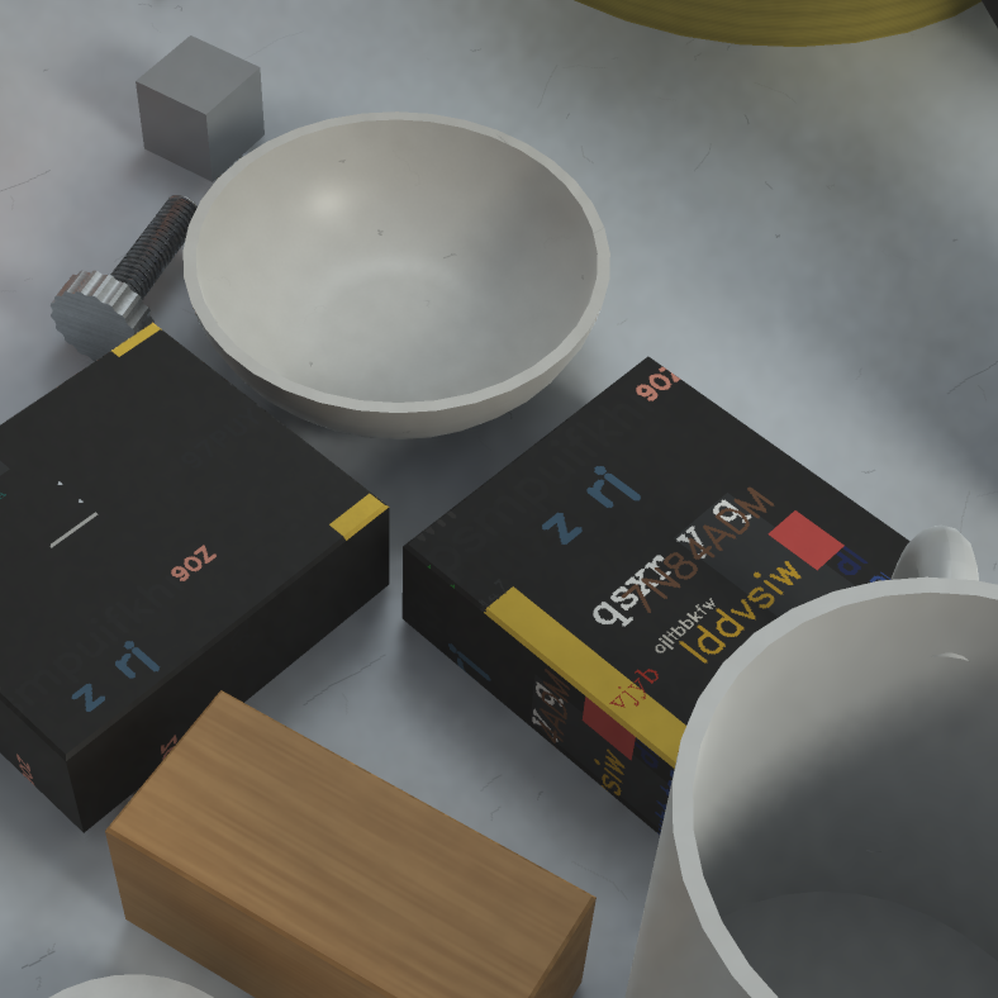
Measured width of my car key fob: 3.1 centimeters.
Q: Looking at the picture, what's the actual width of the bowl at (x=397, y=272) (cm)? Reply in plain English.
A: That'd be about 9.8 centimeters.
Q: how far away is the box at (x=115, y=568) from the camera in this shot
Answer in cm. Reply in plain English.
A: It's roughly 40.1 centimeters from the lens.
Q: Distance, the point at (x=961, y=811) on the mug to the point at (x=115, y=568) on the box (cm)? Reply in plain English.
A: 17.4 centimeters
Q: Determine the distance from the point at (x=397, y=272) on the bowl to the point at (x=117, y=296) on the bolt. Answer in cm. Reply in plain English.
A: roughly 7.3 centimeters
